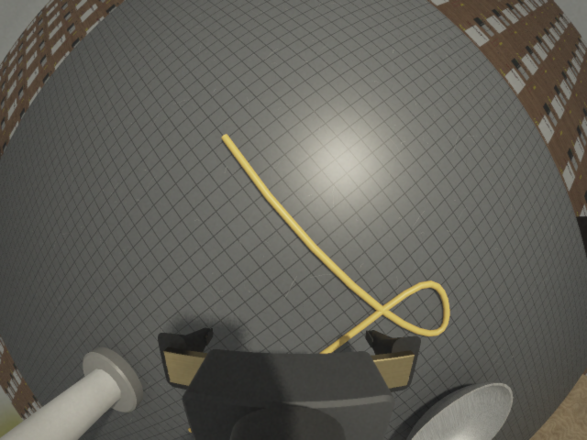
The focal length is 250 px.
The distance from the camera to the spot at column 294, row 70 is 22cm.
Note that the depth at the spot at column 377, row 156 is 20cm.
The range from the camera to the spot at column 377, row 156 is 20cm.
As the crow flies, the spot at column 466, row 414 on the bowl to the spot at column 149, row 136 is 47cm.
